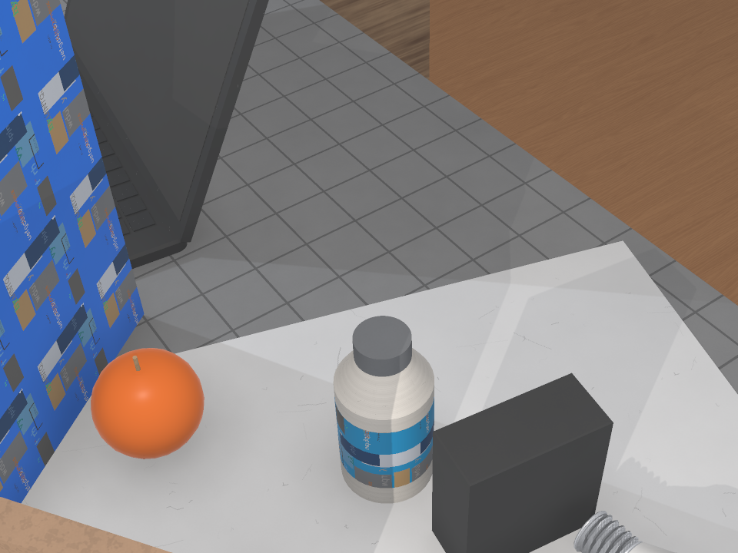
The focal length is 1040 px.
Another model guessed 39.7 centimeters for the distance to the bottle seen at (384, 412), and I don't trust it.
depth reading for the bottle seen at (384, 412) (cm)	52.7
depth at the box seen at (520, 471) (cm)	49.3
